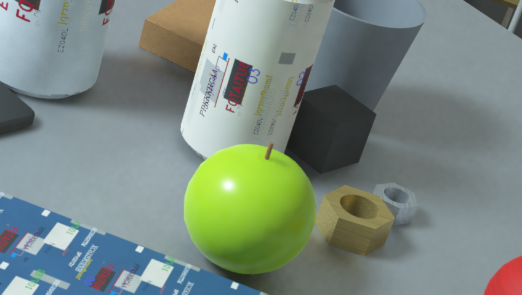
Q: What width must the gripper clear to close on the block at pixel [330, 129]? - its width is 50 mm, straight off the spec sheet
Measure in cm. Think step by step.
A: Real size: about 5.0 cm (your figure)
Answer: 5.0 cm
